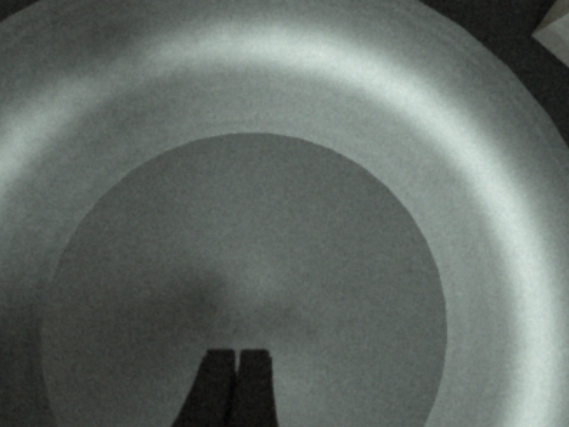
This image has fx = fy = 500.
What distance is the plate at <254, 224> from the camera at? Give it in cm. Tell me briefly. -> About 16.3 cm from the camera.
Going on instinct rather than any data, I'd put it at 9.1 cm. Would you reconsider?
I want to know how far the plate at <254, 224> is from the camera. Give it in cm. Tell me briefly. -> About 16.3 cm from the camera.
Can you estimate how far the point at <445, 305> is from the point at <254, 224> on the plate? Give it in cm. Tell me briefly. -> 7.2 cm
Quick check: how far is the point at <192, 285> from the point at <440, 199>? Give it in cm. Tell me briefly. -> Roughly 8.8 cm.
